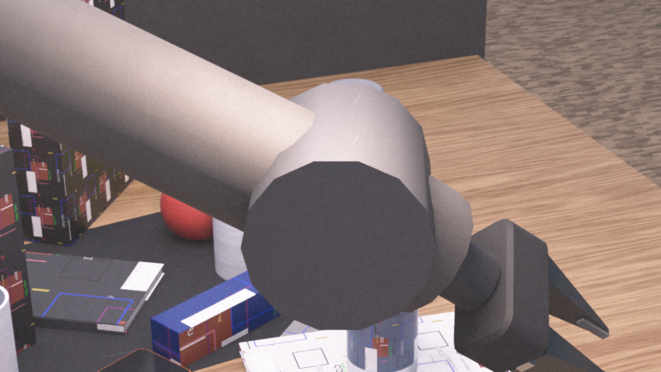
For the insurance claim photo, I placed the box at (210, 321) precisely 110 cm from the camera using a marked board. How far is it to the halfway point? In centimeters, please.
55 cm.
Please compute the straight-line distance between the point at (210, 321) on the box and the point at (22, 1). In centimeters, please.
46 cm.
